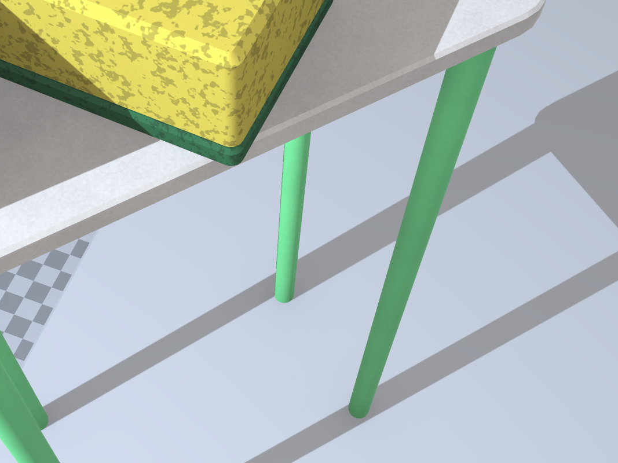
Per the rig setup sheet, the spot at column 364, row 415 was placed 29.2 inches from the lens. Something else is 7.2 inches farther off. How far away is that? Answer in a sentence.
Going by the figure you gave, it's 36.4 inches.

